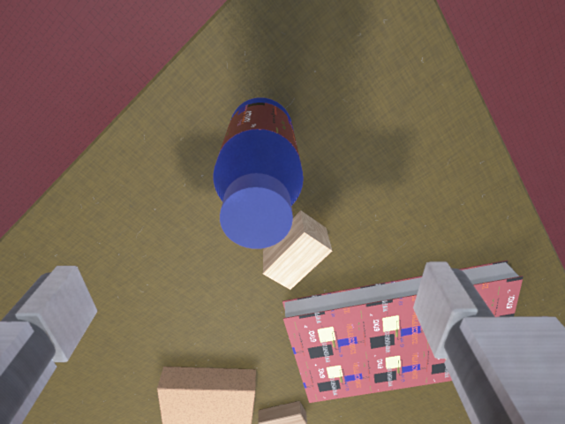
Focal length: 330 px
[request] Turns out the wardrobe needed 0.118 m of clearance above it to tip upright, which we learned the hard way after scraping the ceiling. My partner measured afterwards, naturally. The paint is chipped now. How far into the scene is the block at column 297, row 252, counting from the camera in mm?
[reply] It's roughly 257 millimetres from the lens.
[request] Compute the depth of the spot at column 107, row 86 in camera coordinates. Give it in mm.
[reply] 840 millimetres from the camera.
